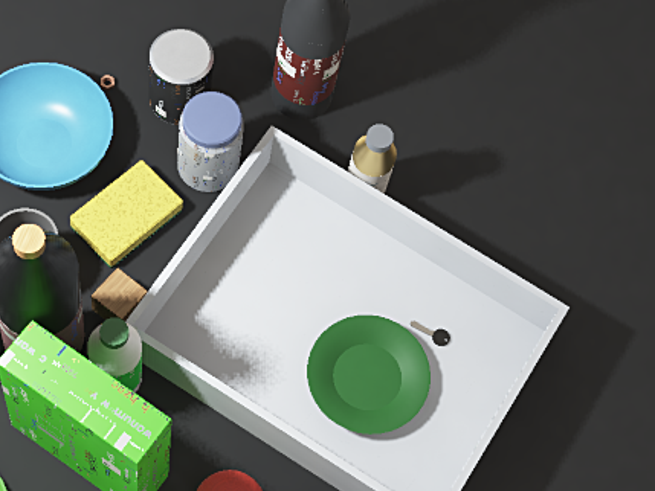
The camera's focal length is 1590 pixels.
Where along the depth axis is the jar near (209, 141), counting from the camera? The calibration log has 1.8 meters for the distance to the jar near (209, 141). 1.8 meters
